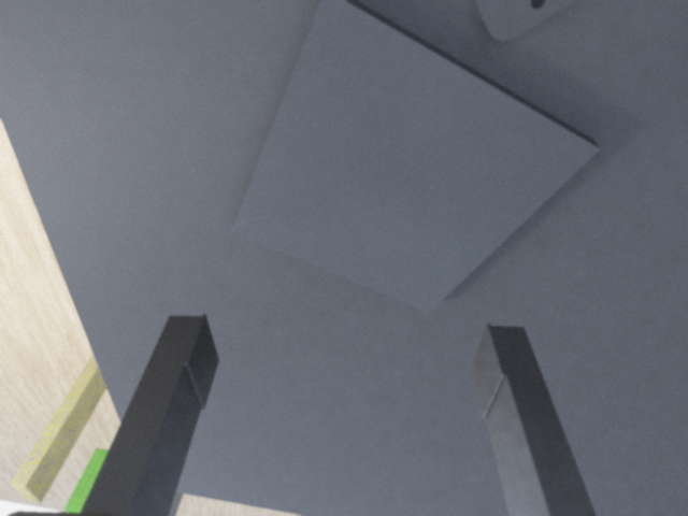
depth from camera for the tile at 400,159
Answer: 14.5 centimetres
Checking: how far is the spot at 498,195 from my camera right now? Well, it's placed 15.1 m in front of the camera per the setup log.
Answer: About 15.1 centimetres, going by the photo. Is 15.1 m a typo?
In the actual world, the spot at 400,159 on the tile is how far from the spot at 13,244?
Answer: 156.7 centimetres
